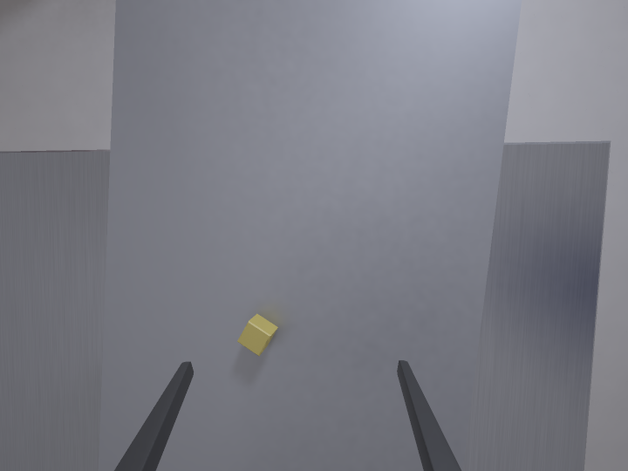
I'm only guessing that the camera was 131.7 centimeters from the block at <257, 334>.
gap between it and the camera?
24.6 centimeters
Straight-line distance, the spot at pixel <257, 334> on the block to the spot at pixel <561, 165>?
25.9 centimeters
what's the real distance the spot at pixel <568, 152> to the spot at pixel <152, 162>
33.4 centimeters
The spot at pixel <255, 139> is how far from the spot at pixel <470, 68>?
17.4 centimeters
